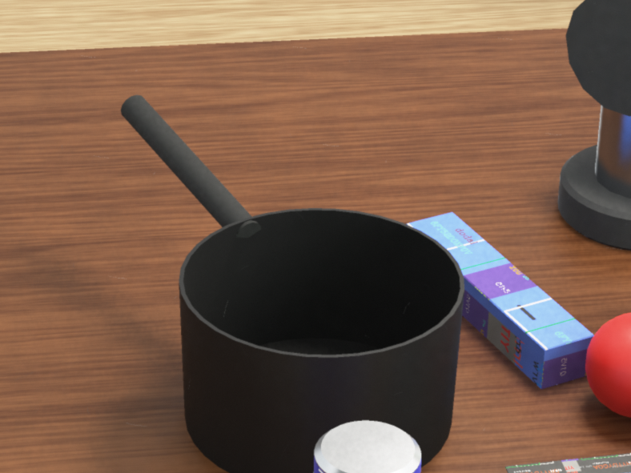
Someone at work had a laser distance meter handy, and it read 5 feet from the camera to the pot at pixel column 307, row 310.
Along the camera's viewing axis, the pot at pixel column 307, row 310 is 5 feet out.
